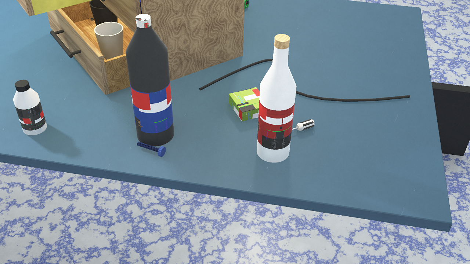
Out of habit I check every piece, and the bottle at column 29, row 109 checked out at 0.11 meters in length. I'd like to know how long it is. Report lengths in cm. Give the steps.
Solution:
Real size ≈ 11.0 cm (from the question)
There's nothing to calculate: the length is 11.0 cm.
